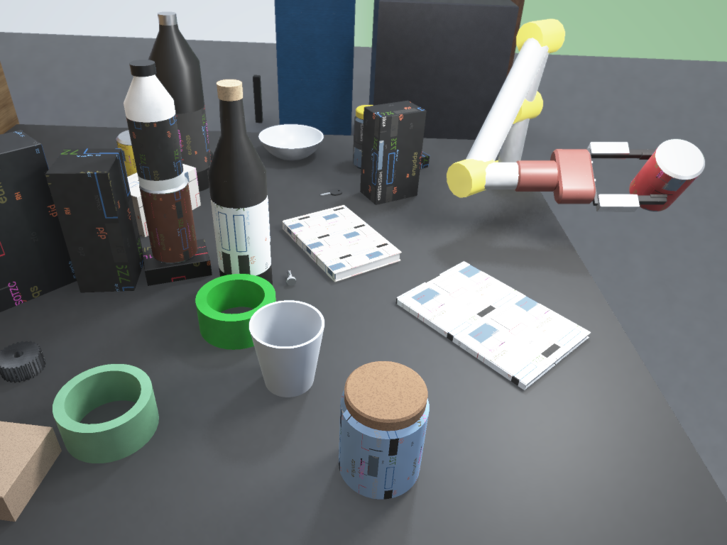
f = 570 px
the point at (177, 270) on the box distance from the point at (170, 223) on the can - 7.9cm
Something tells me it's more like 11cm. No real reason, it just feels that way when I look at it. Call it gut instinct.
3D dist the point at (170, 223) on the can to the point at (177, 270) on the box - 7.9cm
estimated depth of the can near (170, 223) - 80.9cm
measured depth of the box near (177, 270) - 85.3cm
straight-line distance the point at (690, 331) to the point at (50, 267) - 194.5cm
